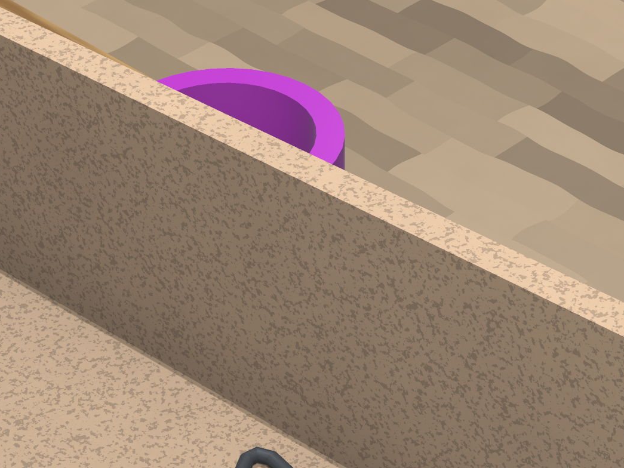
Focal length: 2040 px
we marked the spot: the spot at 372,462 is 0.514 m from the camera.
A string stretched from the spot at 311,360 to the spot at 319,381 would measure 0.006 m.
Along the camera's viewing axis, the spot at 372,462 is 0.514 m out.
